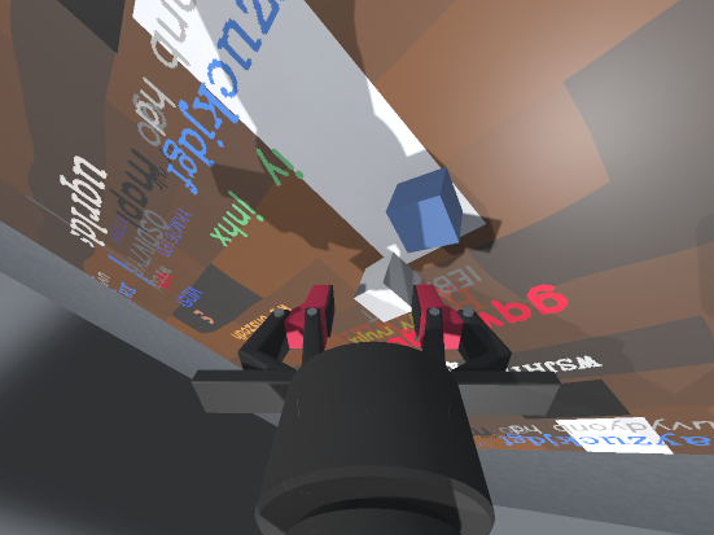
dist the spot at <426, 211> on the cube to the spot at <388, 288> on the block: 5.3 centimeters
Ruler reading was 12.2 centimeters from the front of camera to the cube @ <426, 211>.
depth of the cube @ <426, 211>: 12.2 centimeters
